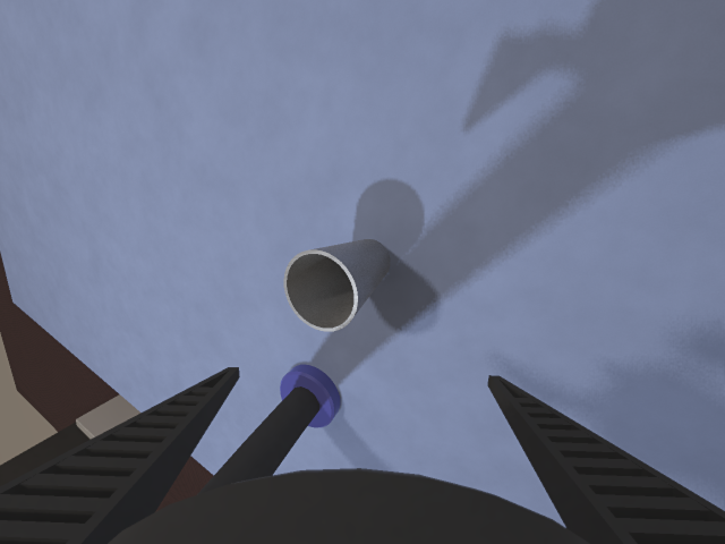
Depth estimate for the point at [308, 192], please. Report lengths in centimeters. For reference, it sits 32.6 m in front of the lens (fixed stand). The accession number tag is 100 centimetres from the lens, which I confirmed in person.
It looks closer to 32.6 centimetres, so I'd double-check that 32.6 m.
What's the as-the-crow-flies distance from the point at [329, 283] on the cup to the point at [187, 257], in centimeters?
roughly 29 centimetres
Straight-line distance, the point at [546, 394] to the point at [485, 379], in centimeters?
5.5 centimetres
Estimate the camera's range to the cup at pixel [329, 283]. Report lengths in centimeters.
Close to 28.5 centimetres.
